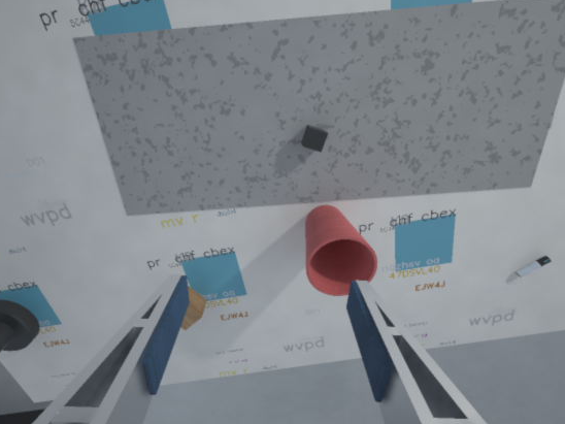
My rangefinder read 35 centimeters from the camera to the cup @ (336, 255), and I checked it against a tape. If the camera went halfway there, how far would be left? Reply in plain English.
It works out to 17.5 centimeters.
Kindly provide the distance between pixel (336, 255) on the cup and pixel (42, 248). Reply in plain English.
36.8 centimeters
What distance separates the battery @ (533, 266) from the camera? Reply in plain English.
Depth: 40.8 centimeters.
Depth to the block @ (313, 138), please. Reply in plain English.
31.3 centimeters from the camera.
